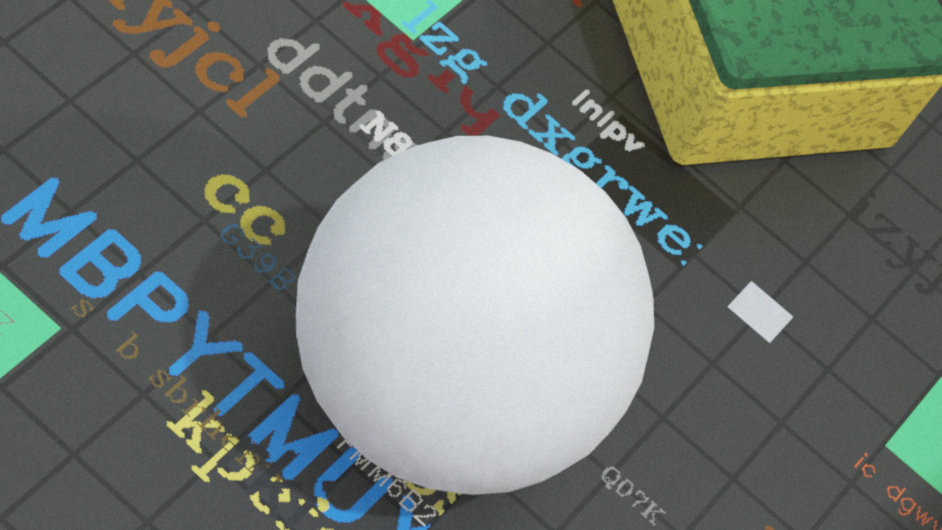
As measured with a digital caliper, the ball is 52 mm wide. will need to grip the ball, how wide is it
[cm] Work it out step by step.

True size ≈ 5.2 cm (your figure)
Answer: 5.2 cm
